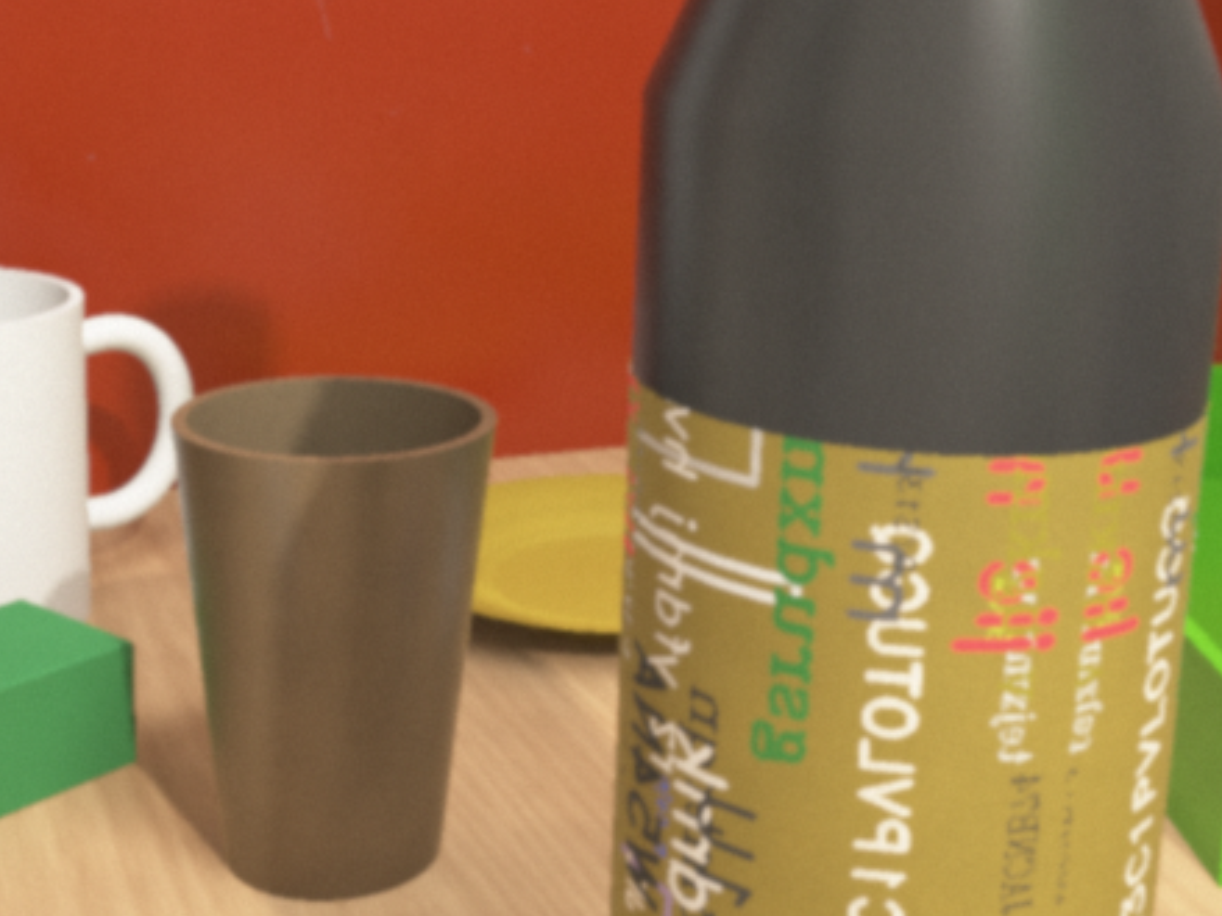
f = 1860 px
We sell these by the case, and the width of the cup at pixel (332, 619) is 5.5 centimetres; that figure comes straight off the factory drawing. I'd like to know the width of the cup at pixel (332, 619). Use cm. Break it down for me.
Physical size ≈ 5.5 cm, as given
No estimate is needed, so the answer is 5.5 cm.
